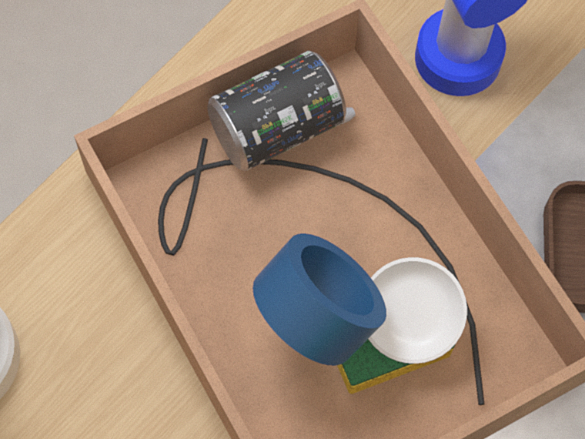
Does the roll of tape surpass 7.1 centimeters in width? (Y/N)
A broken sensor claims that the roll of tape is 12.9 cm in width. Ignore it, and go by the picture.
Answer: Y
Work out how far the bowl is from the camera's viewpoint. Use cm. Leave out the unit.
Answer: 104.5
